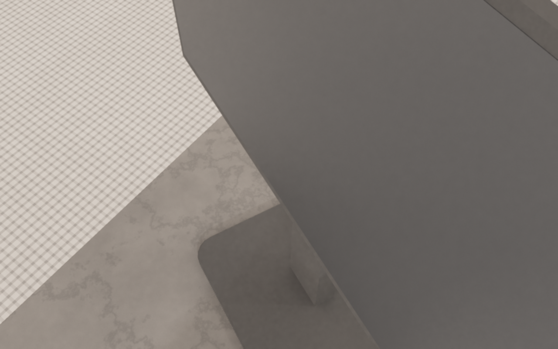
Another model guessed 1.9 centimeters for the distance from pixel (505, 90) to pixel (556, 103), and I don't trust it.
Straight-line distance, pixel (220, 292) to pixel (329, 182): 28.5 centimeters.
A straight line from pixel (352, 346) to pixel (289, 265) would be 11.6 centimeters long.
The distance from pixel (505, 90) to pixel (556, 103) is 2.1 centimeters.
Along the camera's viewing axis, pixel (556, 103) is 17 centimeters out.
